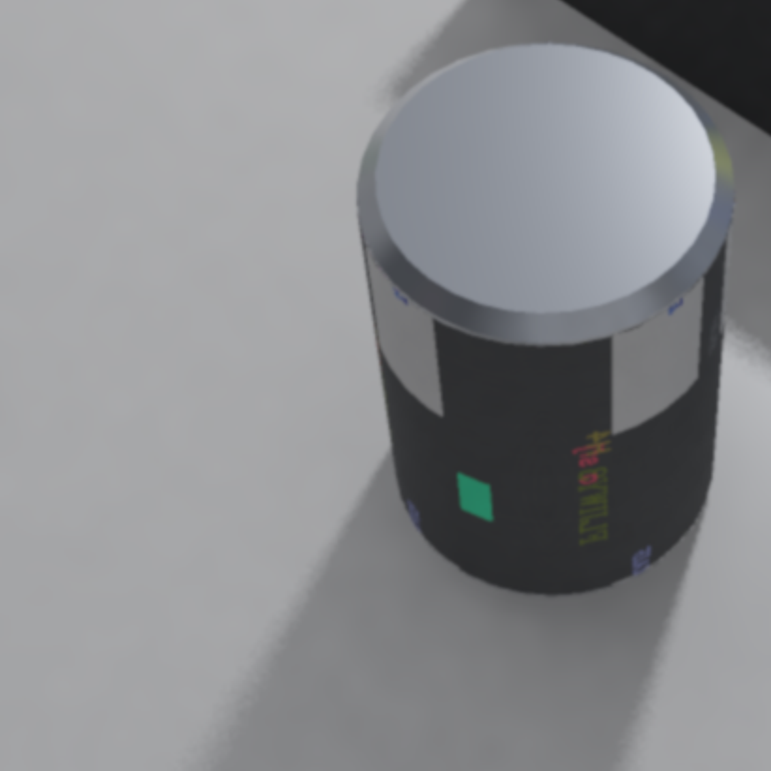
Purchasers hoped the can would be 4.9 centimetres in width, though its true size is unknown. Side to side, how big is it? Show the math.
Distance from the camera ≈ 46.3 cm
Edge pixels: (374, 319), (725, 319)
Size in the image = 725 - 374 = 351 px
Focal length ≈ 2310 px
Physical size = distance from the camera * size in the image / focal length = 46.3 * 351 / 2310 = 7.0 cm
